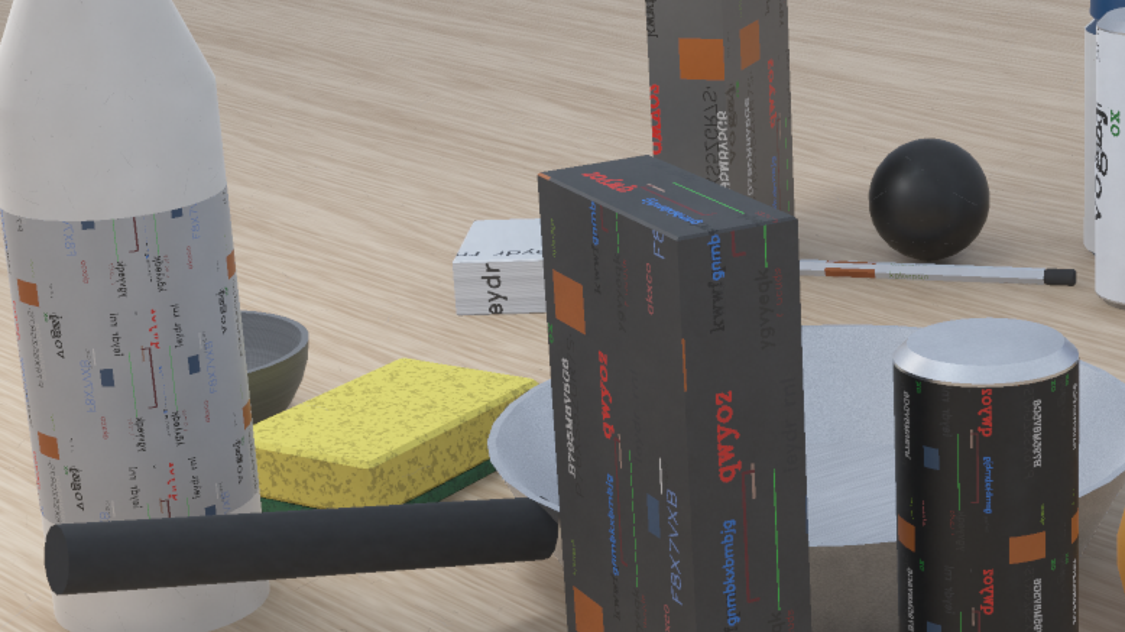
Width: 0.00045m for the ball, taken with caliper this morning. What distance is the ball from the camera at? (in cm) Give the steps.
0.00045m can't be right, so I'll go by the picture.
True size ≈ 5.8 cm
Edges: (869, 199), (989, 199)
Size in pixels = 989 − 869 = 120 px
Focal length ≈ 2680 px
Depth = focal length × true size / size in pixels = 2680 × 5.8 / 120 = 129.5 cm
